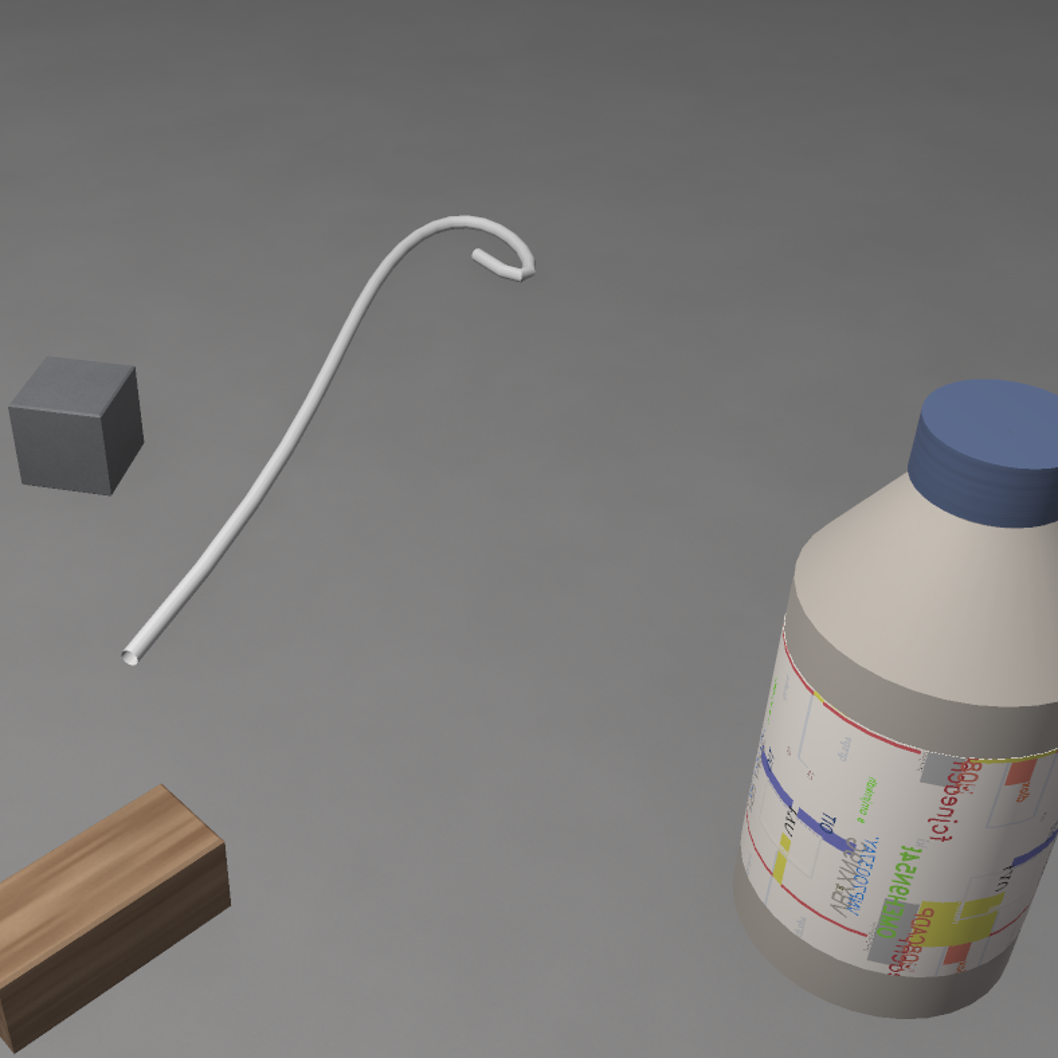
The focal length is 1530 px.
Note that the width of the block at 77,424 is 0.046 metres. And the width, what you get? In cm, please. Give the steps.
Physical size = 4.6 cm (your figure)
So the width is 4.6 cm.
